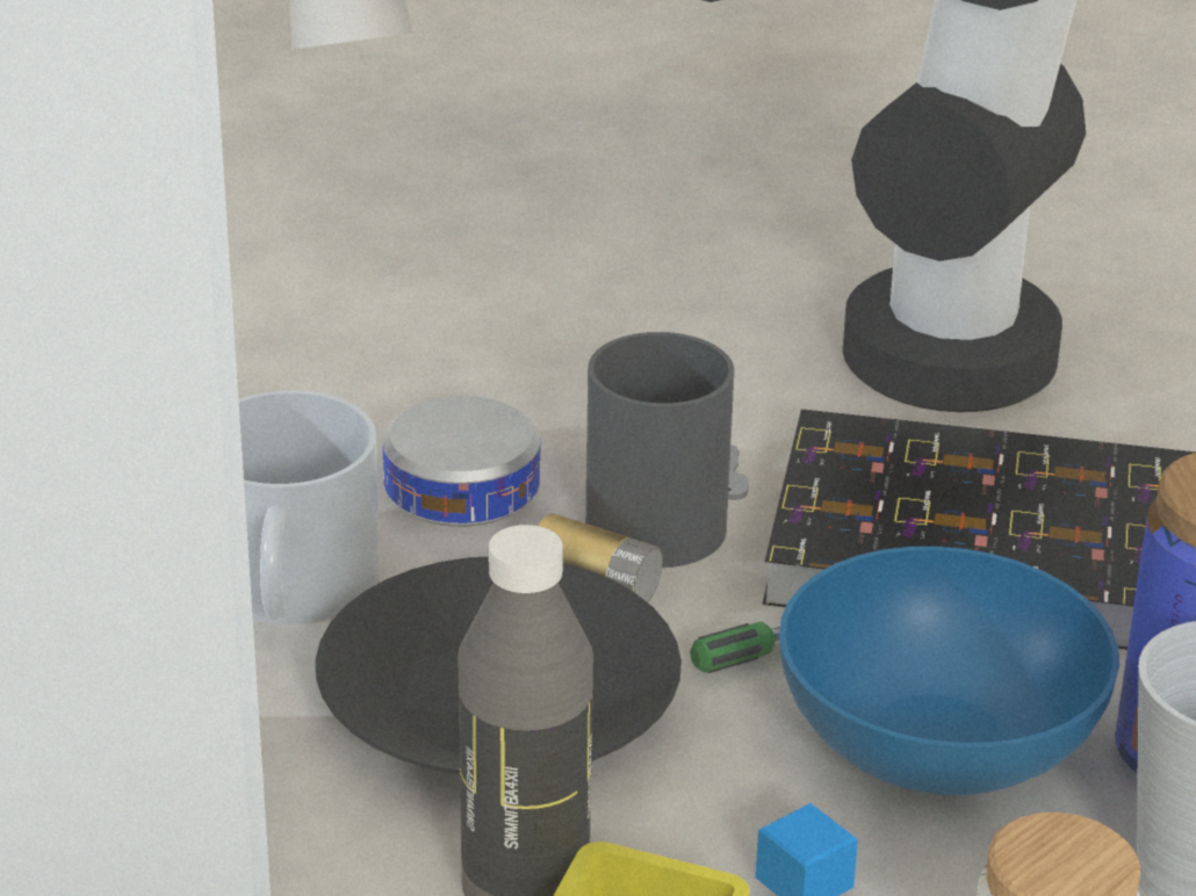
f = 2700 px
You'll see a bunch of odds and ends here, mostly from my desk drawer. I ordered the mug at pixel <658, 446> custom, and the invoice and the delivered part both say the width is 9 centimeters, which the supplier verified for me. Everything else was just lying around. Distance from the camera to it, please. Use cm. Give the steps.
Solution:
Physical size = 9.0 cm (your figure)
Edge pixels: (586, 448), (729, 450)
Size in the image = √((729 − 586)² + (450 − 448)²) = 143 px
Depth = focal length × physical size ÷ size in the image = 2700 × 9.0 ÷ 143 = 169.9 cm
